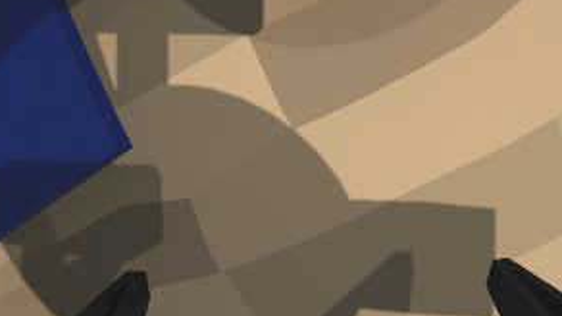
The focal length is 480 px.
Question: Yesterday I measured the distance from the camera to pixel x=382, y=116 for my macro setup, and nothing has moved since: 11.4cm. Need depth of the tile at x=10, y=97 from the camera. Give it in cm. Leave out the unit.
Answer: 13.7

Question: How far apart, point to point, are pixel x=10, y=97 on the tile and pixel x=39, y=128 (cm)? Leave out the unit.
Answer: 1.7

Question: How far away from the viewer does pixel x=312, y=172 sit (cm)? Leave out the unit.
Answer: 12

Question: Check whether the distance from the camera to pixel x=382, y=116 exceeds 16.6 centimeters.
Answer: no

